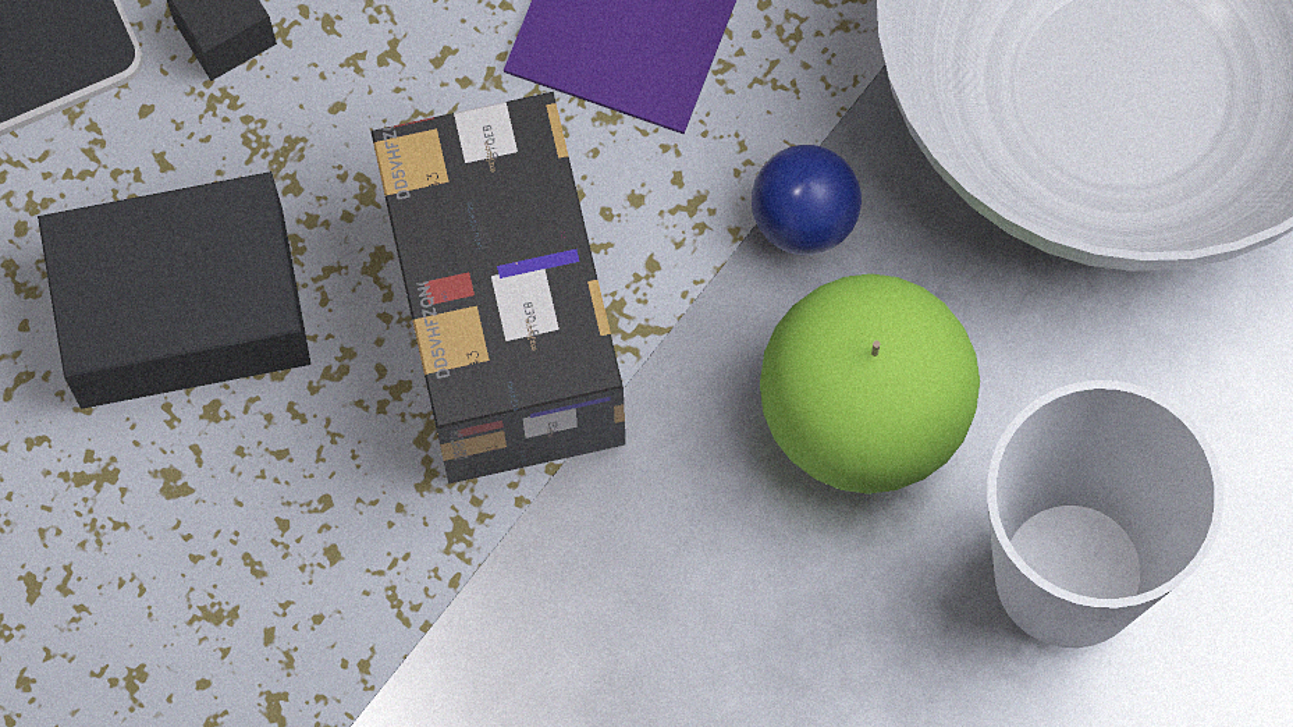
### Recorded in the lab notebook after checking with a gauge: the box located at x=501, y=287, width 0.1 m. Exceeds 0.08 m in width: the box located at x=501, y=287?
yes

